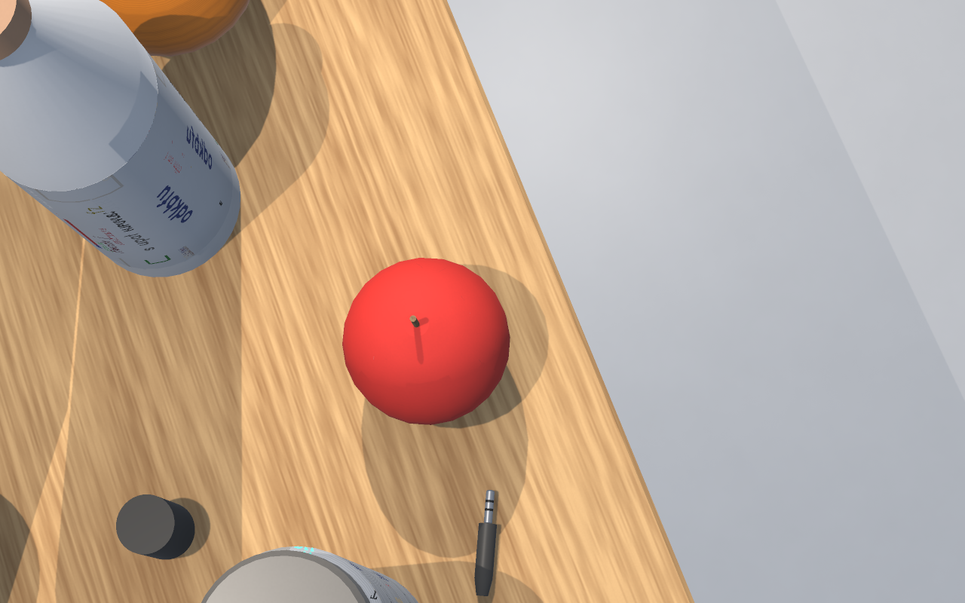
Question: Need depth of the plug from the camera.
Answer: 64.2 centimeters

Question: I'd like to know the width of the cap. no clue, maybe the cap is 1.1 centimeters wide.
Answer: 2.3 centimeters

